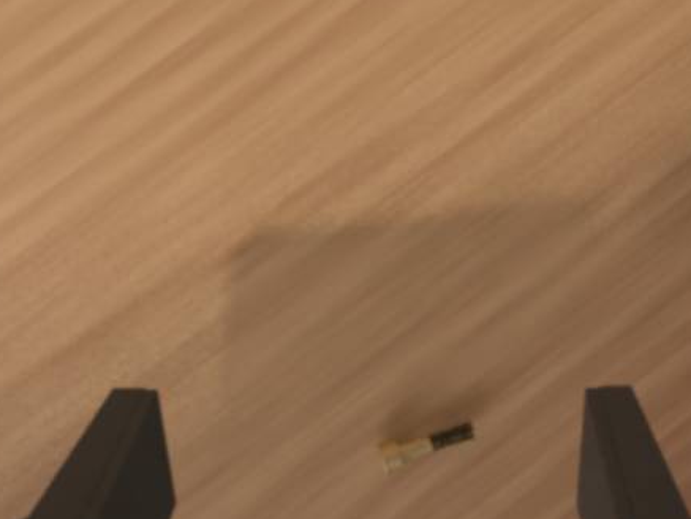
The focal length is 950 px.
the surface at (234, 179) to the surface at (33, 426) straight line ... 6cm
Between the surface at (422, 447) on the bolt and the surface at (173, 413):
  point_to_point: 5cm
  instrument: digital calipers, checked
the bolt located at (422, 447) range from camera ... 19cm
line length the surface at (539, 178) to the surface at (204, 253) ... 7cm
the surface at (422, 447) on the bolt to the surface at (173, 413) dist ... 5cm
